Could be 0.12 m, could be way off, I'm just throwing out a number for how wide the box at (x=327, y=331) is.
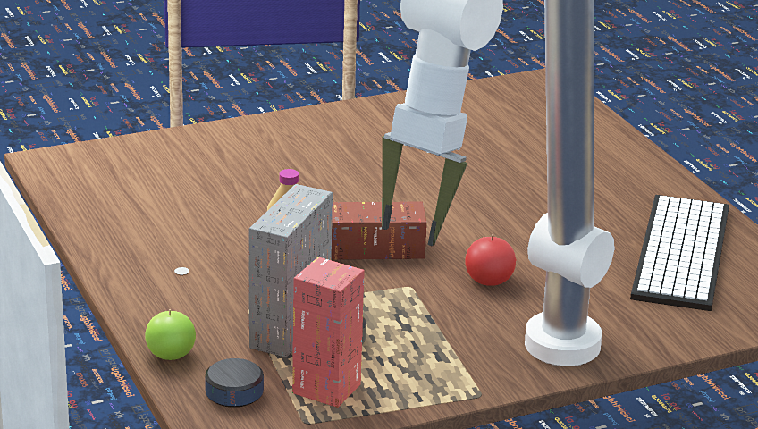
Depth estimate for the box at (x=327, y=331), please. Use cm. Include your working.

Actual size ~ 10.0 cm
Edges: (293, 331), (361, 333)
Size in pixels = sqrt((361 - 293)**2 + (333 - 331)**2) = 68 px
Focal length ~ 1920 px
Depth = focal length * actual size / size in pixels = 1920 * 10.0 / 68 = 282.4 cm
